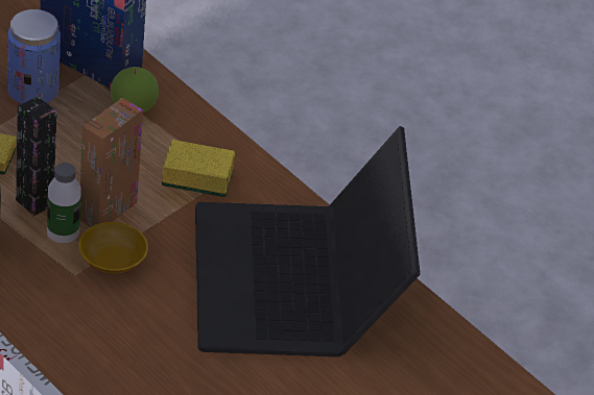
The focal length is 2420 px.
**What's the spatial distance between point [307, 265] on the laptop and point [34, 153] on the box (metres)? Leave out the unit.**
0.43

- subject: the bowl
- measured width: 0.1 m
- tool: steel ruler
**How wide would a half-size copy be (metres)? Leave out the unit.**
0.05

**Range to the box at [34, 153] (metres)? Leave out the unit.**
3.48

